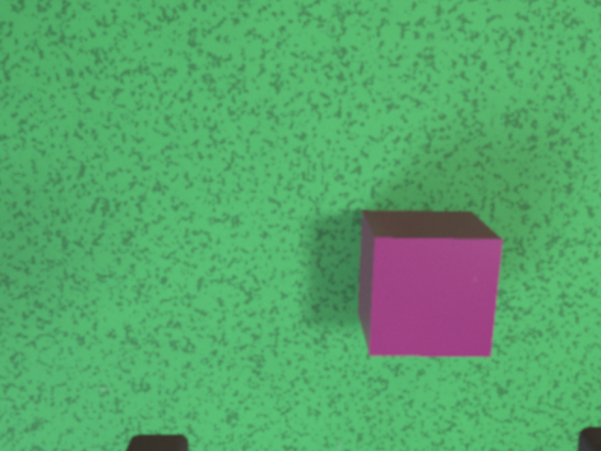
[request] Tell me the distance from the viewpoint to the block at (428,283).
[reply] Around 25.1 cm
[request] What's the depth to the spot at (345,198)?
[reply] Around 28.9 cm
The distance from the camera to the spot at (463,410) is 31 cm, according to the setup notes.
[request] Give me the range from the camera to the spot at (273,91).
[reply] Around 27.6 cm
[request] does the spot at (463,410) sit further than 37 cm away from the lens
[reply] No
